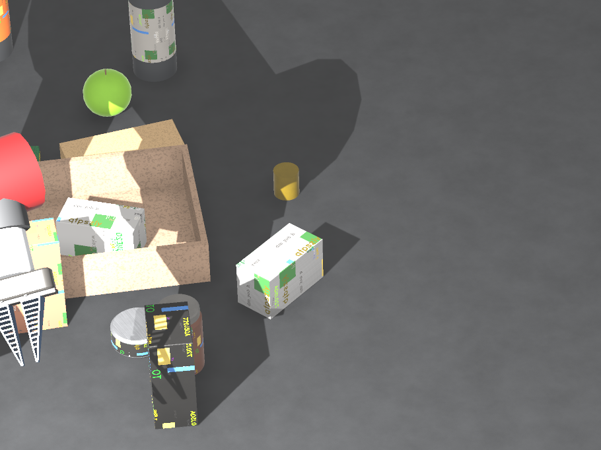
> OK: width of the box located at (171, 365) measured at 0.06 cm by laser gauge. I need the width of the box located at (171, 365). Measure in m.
I think there's been a mix-up: it looks like 0.06 m, not 0.06 cm.
